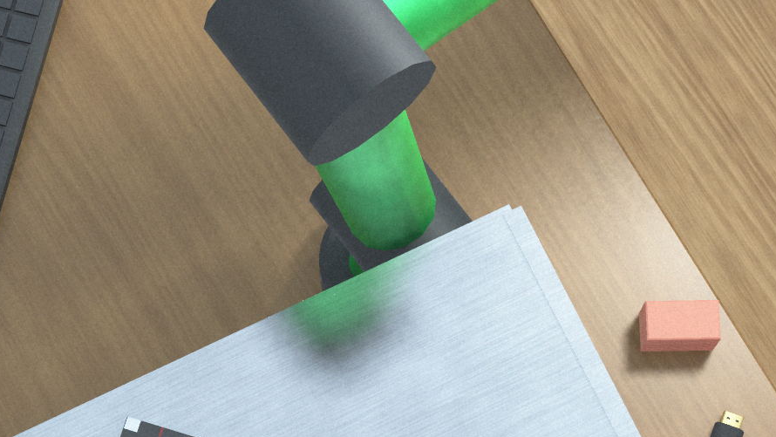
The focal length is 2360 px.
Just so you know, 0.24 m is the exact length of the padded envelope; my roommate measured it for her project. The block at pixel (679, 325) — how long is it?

0.05 m

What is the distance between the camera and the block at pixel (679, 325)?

1.44 m

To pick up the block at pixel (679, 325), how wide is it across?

0.03 m

